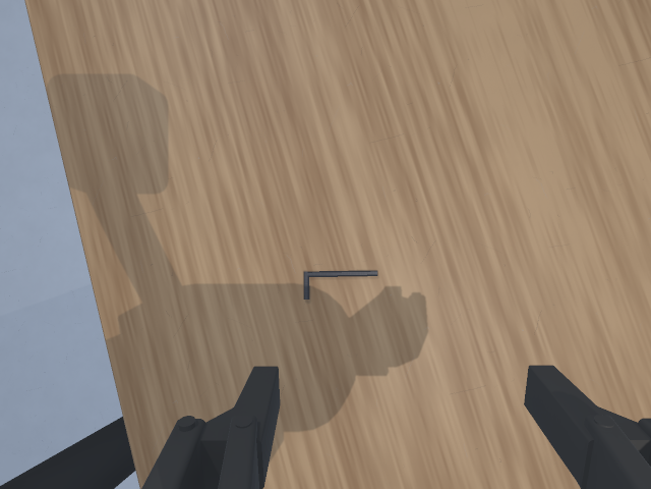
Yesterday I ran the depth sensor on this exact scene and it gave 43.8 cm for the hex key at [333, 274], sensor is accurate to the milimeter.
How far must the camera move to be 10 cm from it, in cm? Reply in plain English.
That would be 33.8 cm.
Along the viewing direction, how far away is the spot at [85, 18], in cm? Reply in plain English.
The scene depth at the spot at [85, 18] is 48.6 cm.
